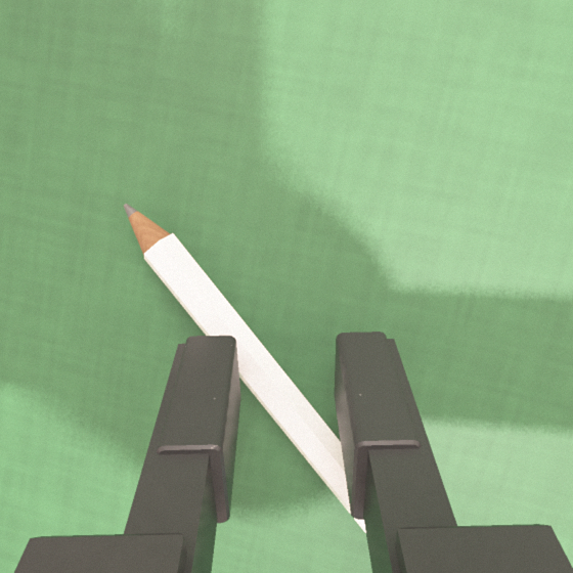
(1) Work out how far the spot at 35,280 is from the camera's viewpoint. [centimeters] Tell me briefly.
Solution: Depth: 14.1 cm.
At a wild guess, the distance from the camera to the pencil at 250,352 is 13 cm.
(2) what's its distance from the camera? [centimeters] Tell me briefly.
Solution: The pencil at 250,352 sits about 12.6 cm away.
